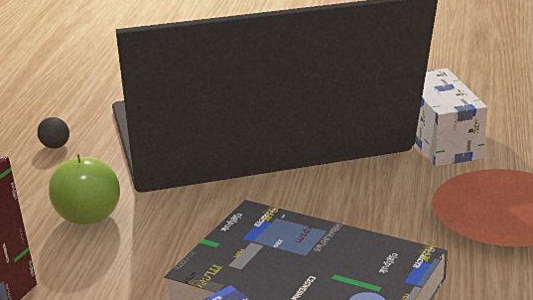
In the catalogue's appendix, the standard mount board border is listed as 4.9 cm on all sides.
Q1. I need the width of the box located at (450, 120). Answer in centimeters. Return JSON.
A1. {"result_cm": 8.2}

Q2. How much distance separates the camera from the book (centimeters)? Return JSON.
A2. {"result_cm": 96.1}

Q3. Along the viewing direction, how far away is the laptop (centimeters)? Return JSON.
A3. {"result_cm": 110}

